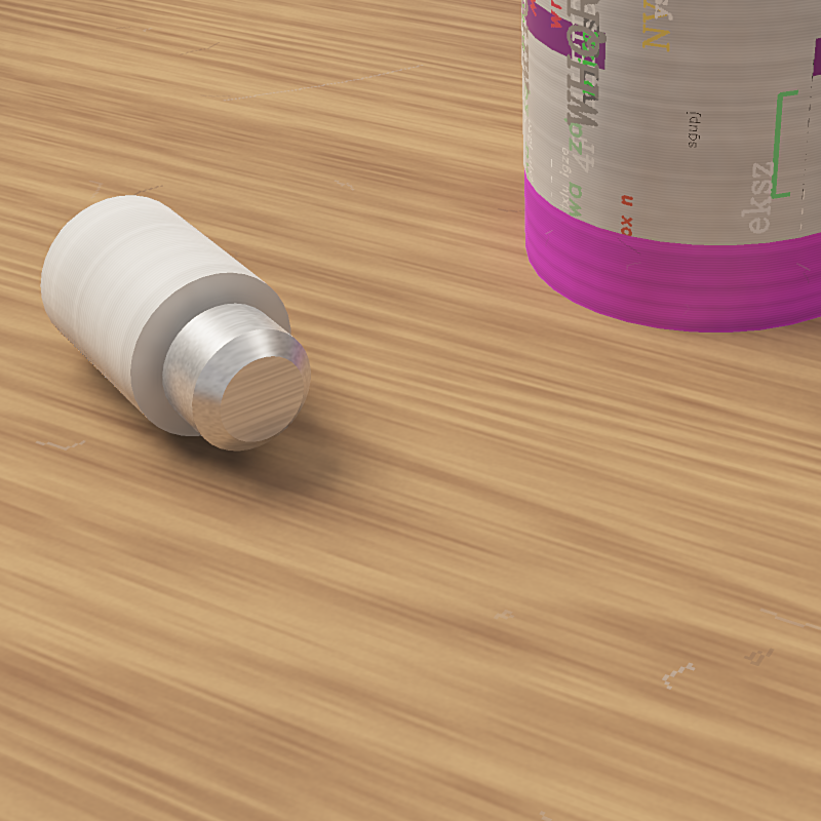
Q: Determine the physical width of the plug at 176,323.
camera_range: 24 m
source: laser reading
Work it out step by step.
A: 24 m can't be right, so I'll go by the picture.
Distance from the camera ≈ 23.9 cm
Edge pixels: (116, 387), (238, 262)
Size in pixels = √((238 - 116)² + (387 - 262)²) = 175 px
Focal length ≈ 1750 px
Physical size = distance from the camera · size in pixels / focal length = 23.9 · 175 / 1750 = 2.4 cm
